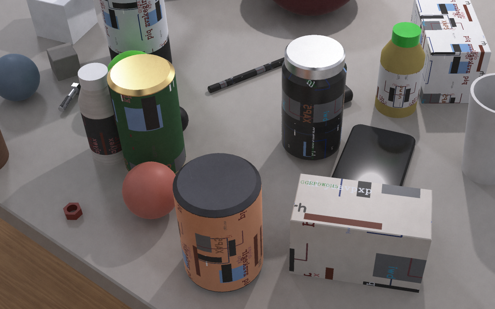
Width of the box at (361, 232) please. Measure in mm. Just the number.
117
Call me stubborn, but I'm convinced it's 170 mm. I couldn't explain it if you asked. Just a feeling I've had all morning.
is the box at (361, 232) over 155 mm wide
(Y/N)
N
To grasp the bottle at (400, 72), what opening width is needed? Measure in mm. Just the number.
46
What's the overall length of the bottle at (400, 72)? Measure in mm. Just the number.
110
